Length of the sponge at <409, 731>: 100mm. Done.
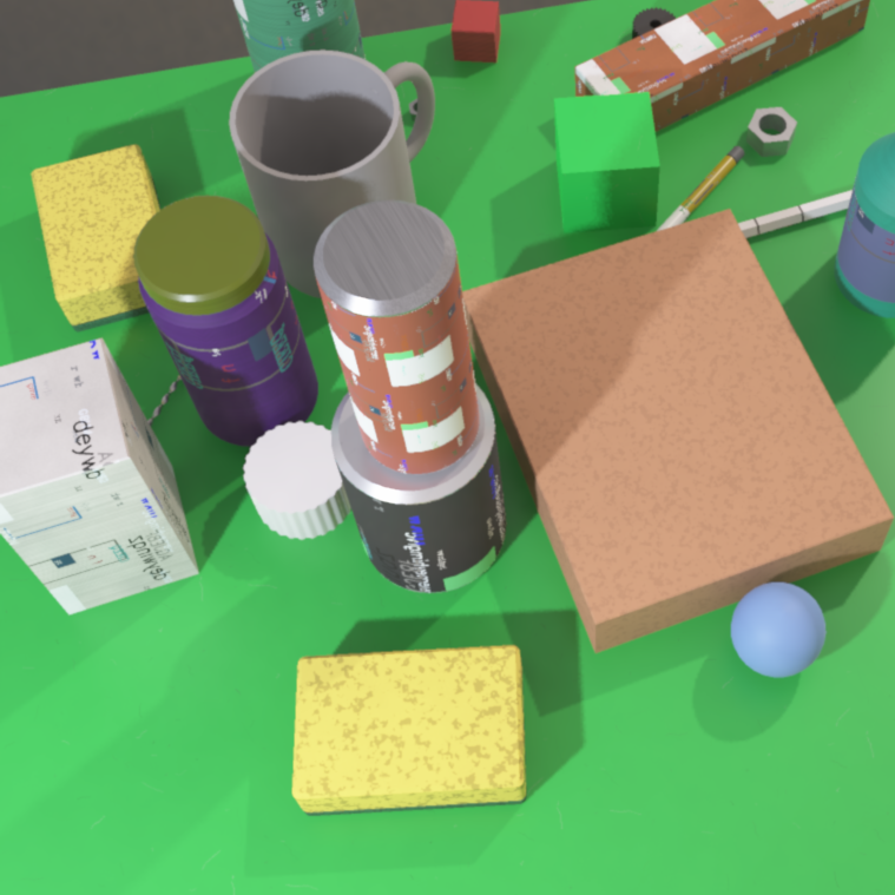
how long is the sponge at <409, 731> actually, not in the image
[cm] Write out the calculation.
True size: about 10.0 cm, as given
Answer: 10.0 cm
